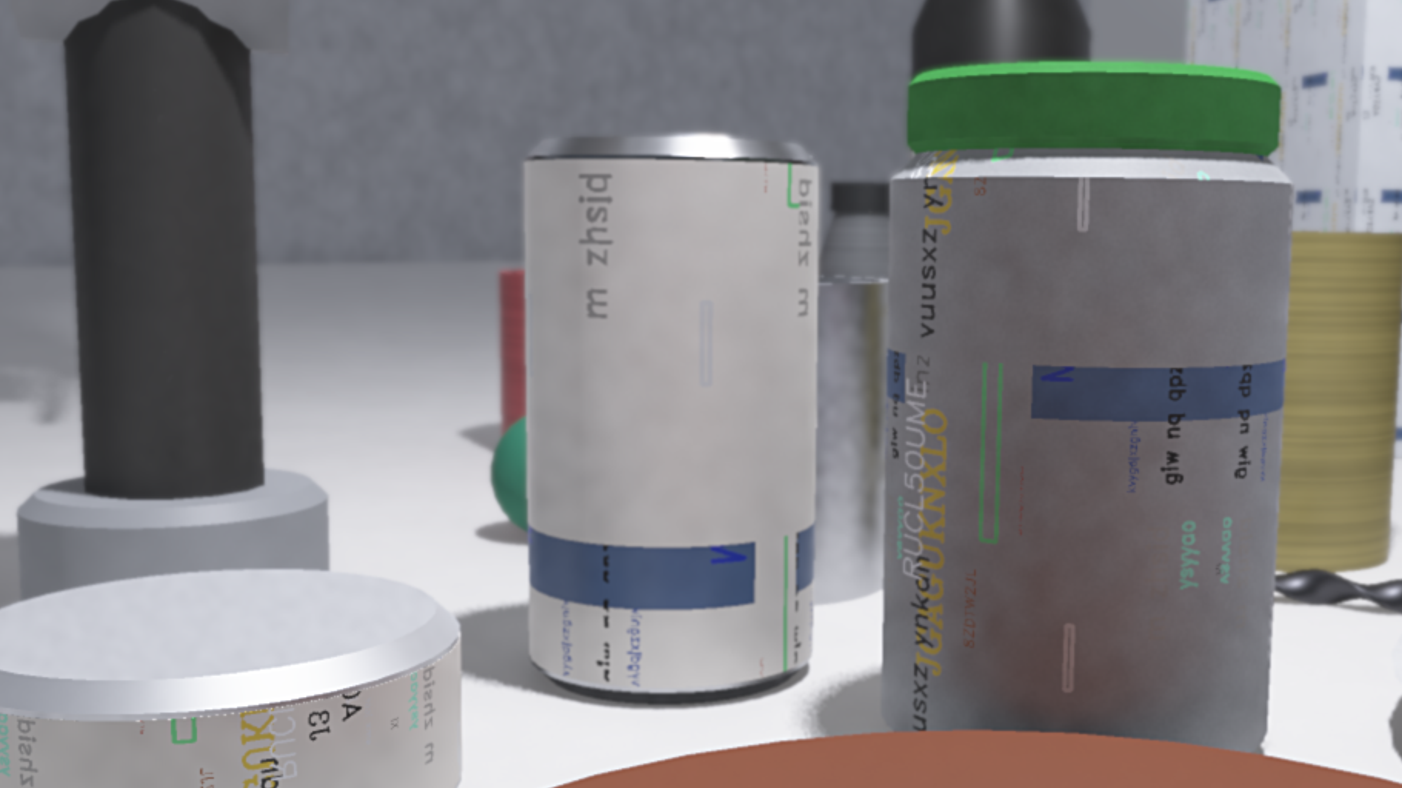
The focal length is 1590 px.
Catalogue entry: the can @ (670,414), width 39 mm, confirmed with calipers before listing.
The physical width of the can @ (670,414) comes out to 39 mm.
